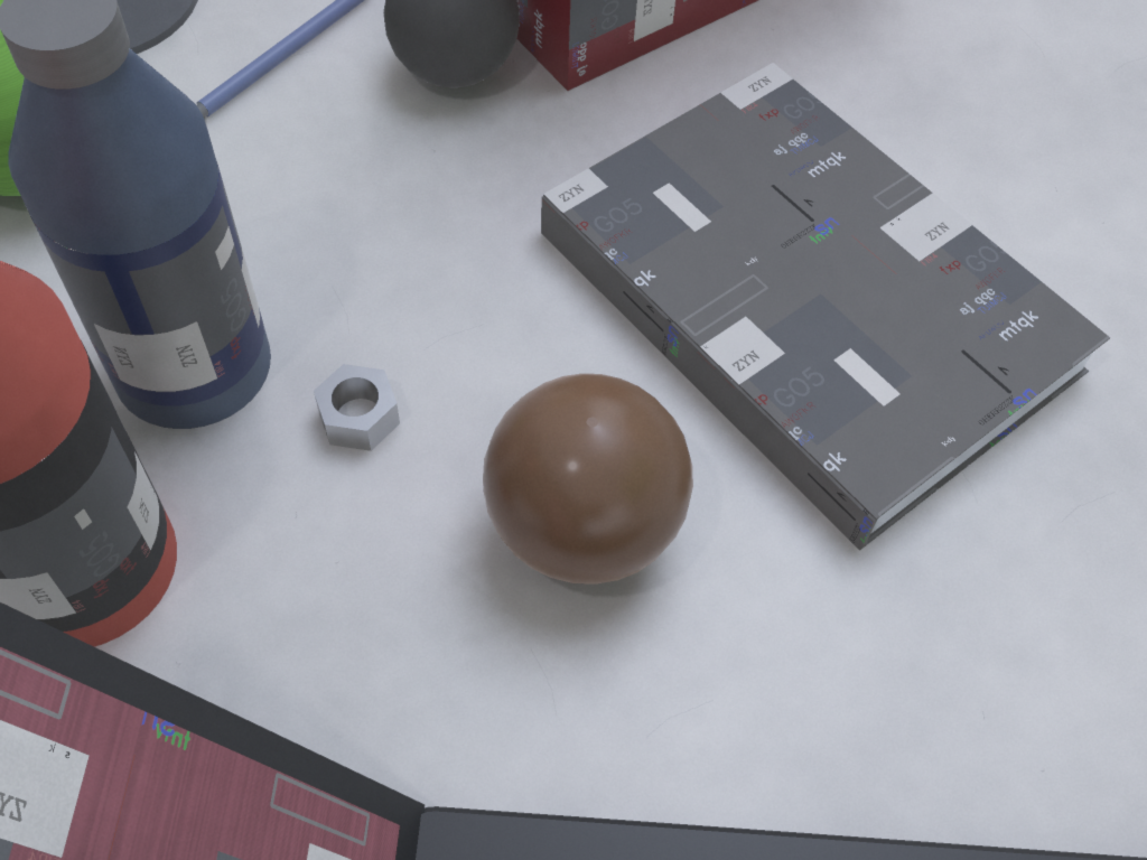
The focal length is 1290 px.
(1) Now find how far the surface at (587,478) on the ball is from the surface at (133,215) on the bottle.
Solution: roughly 0.149 metres
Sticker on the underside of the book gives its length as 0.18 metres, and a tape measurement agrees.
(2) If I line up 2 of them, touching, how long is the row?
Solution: 0.36 metres
